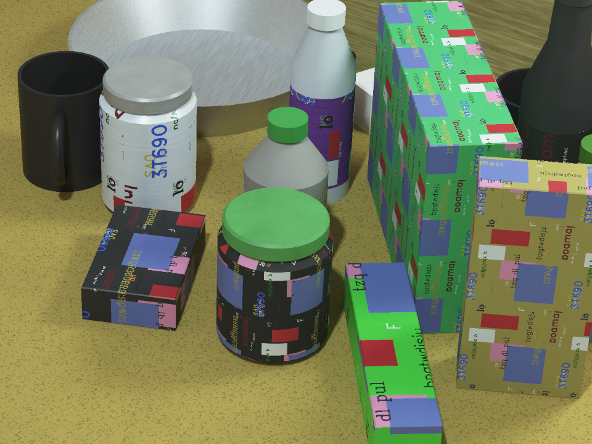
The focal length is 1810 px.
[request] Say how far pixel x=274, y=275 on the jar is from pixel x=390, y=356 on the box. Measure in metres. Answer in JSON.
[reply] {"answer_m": 0.1}
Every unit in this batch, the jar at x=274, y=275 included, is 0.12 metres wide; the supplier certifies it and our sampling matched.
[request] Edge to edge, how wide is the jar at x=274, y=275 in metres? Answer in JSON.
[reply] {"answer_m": 0.12}
